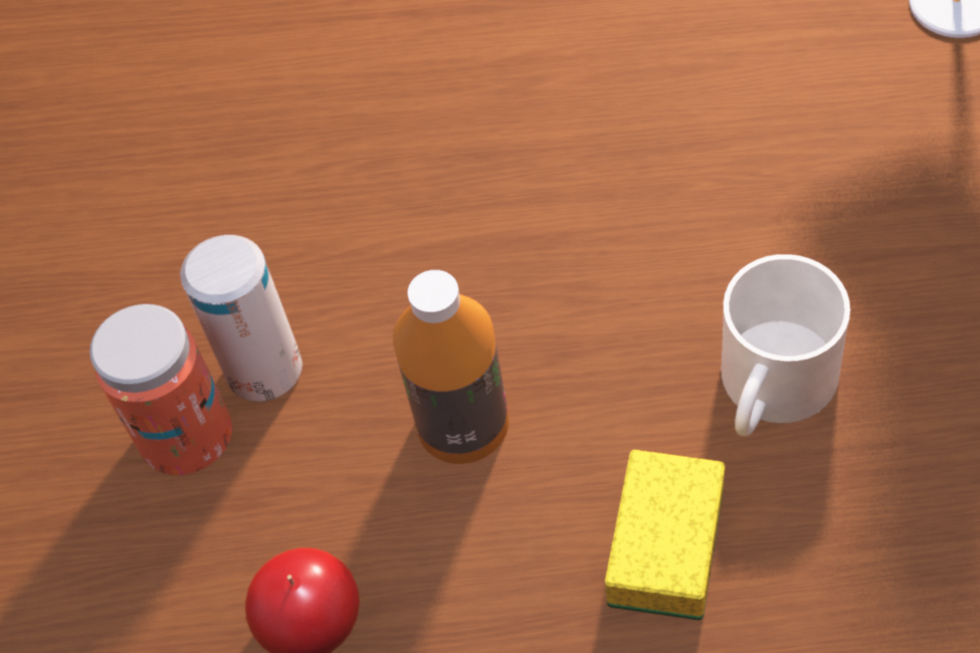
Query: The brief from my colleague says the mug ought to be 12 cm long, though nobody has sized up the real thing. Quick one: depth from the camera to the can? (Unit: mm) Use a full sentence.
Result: The can is at a depth of 1042 mm.
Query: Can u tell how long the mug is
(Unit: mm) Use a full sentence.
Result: The overall length of the mug works out to 115 mm.
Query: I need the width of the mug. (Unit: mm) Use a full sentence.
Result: Width-wise, the mug comes in at 82 mm.
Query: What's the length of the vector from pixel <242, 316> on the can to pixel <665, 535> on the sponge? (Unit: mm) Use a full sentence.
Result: The distance from pixel <242, 316> on the can to pixel <665, 535> on the sponge is 306 mm.
